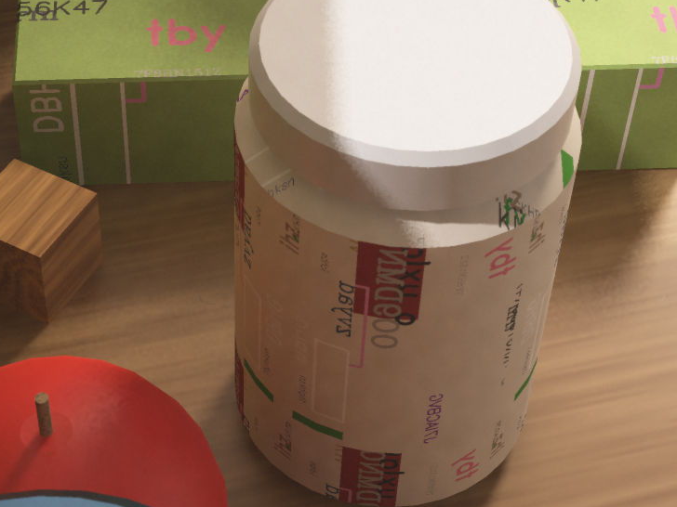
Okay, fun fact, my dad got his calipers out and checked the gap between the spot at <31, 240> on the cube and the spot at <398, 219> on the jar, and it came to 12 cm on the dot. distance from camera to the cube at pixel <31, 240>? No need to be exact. ~39 cm.
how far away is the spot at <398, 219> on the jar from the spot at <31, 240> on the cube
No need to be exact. 12 cm.
